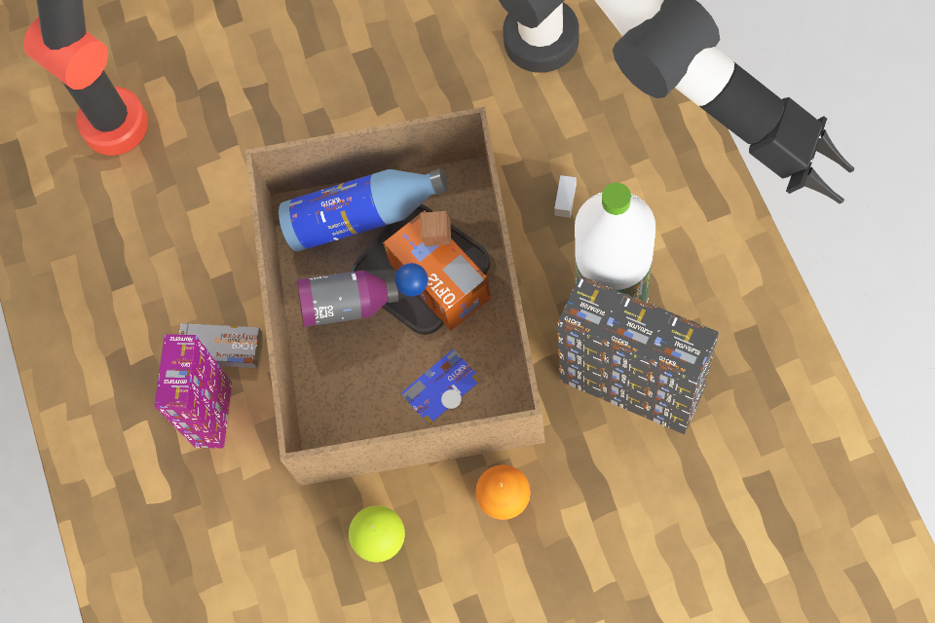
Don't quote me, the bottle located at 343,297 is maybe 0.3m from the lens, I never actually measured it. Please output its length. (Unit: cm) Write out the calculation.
Distance from the camera ≈ 171.4 cm
Edges: (300, 303), (397, 289)
Size in pixels = √((397 − 300)² + (303 − 289)²) = 98 px
Focal length ≈ 1410 px
Physical size = distance from the camera × size in pixels / focal length = 171.4 × 98 / 1410 = 11.9 cm
